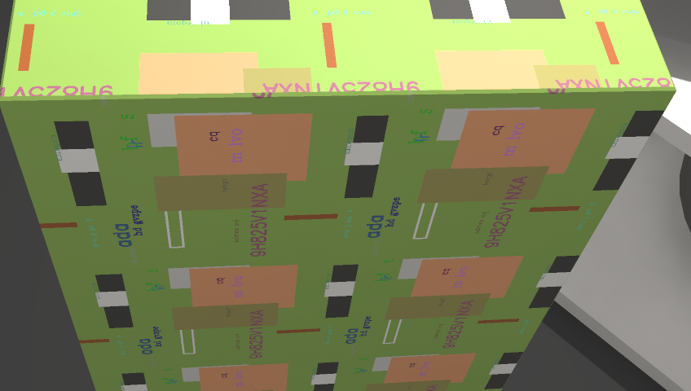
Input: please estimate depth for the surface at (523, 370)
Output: about 534 mm
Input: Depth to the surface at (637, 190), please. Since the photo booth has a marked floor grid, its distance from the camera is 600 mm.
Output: 600 mm
